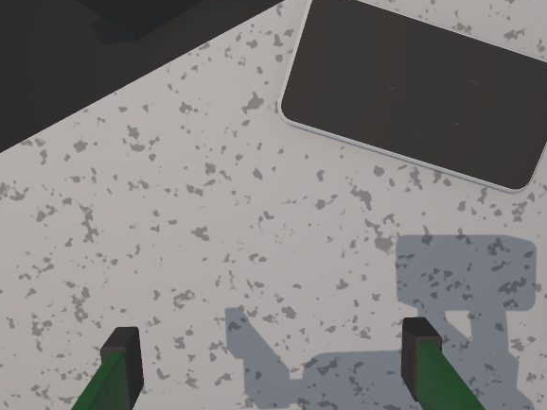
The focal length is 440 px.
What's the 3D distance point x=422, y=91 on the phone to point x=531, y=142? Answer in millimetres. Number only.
68
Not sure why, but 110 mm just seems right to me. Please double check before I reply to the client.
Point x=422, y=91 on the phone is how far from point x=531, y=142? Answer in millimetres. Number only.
68
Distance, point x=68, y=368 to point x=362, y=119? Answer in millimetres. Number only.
241
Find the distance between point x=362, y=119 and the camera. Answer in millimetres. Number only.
244
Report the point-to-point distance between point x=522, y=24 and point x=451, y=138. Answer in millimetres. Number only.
72
